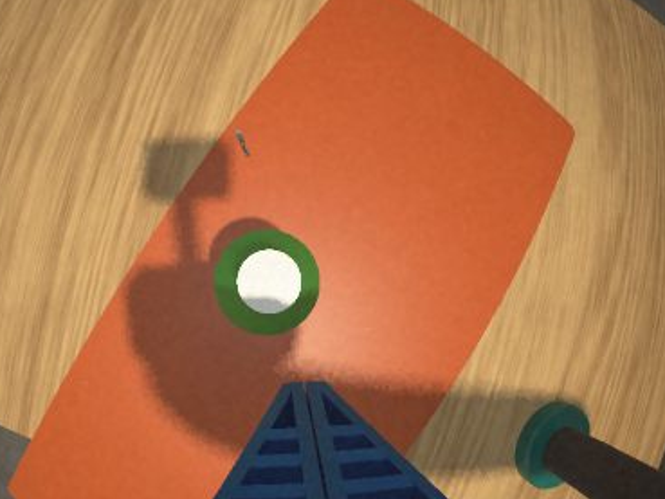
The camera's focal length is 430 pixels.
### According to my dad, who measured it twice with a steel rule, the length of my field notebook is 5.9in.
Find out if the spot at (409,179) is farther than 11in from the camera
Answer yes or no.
yes

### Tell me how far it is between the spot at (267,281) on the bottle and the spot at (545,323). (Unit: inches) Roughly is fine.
Looks like 12in.

